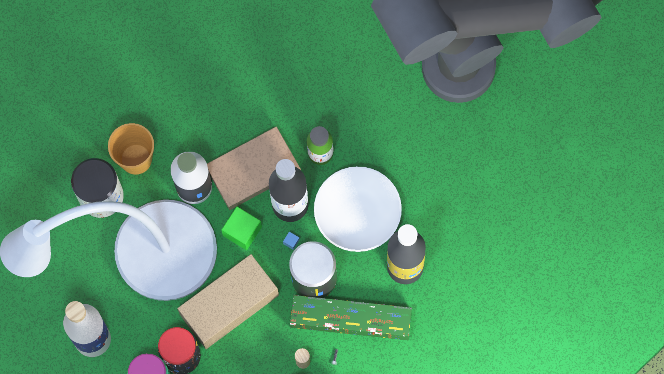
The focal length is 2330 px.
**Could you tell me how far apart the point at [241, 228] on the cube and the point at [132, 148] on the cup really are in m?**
about 0.24 m

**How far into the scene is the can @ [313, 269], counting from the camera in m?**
about 3.69 m

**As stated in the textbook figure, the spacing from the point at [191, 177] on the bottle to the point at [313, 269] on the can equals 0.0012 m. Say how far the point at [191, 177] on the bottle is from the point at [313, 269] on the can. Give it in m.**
0.0012 m can't be right. It looks like about 0.24 m.

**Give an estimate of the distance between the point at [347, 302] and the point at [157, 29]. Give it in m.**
about 0.57 m

